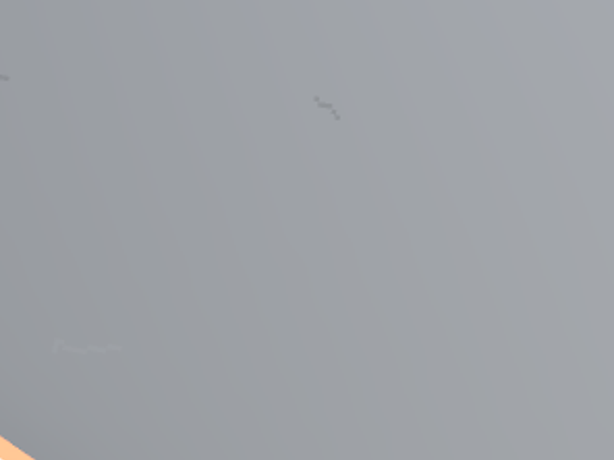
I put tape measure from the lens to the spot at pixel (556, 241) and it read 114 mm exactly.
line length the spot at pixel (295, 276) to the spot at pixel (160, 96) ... 19 mm
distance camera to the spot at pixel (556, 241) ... 114 mm
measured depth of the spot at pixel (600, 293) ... 113 mm
